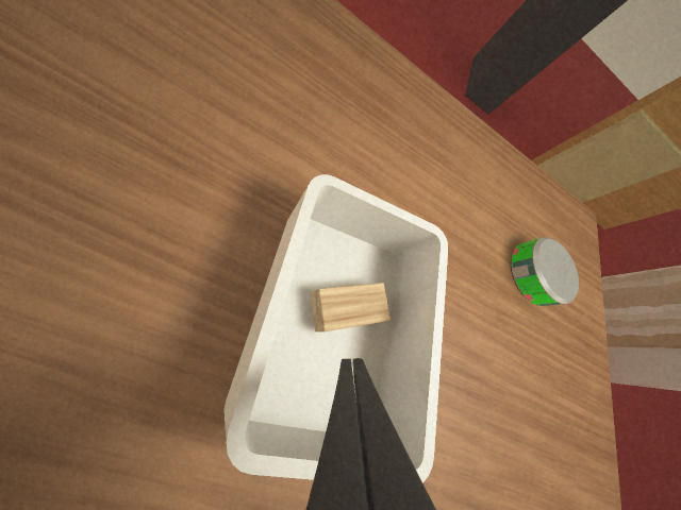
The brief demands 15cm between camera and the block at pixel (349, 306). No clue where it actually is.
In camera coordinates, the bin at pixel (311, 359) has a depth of 20.5cm.
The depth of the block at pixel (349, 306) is 20.6cm.
